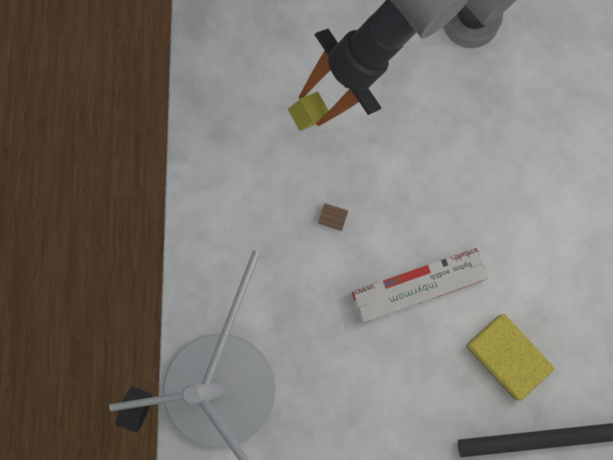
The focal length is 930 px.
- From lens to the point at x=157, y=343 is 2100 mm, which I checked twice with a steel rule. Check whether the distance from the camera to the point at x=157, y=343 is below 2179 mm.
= Yes.
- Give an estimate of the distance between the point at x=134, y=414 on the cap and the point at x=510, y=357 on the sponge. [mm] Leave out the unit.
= 497
